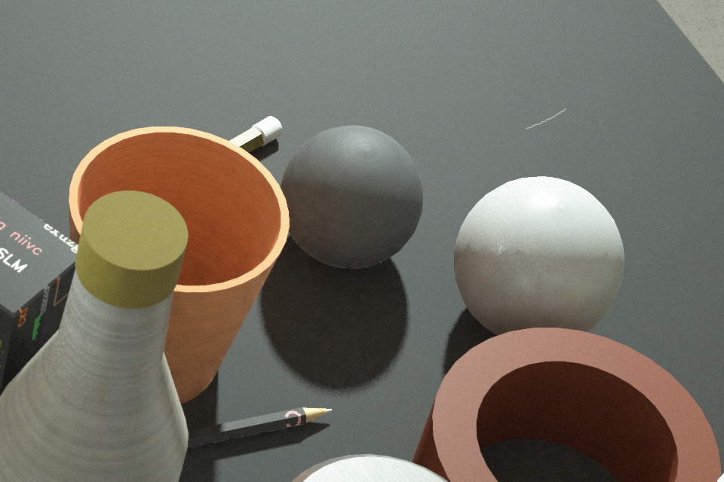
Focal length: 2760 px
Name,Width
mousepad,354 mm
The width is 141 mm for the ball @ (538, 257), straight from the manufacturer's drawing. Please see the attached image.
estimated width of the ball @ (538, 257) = 141 mm
